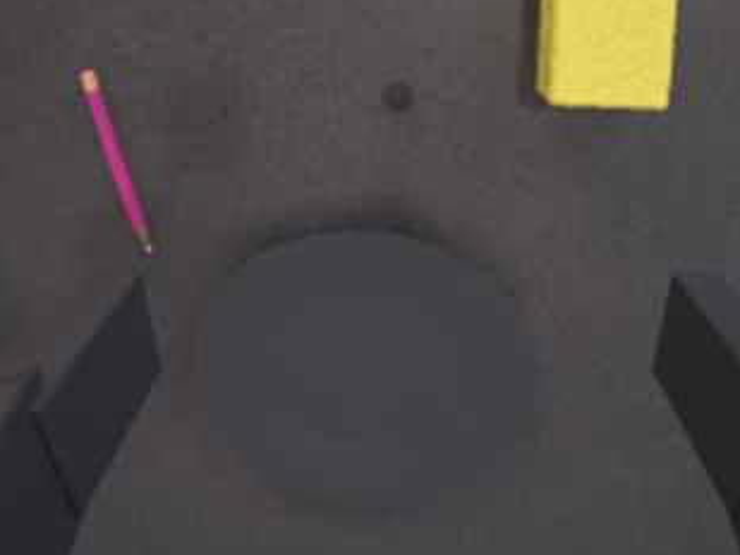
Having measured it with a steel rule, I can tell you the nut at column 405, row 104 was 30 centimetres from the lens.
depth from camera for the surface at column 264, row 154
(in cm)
32.3 centimetres
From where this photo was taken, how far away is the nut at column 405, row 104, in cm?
30 centimetres
